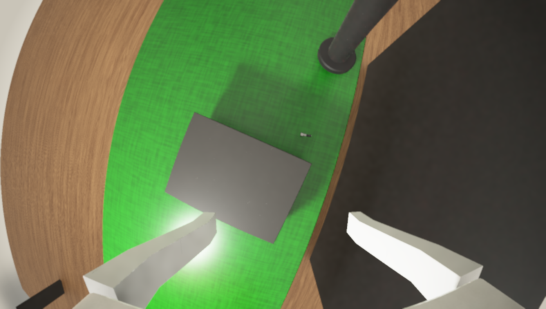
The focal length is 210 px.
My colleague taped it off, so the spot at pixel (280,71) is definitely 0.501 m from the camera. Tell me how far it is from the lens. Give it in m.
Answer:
0.501 m
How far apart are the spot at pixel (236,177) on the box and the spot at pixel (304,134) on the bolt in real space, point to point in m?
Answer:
0.194 m
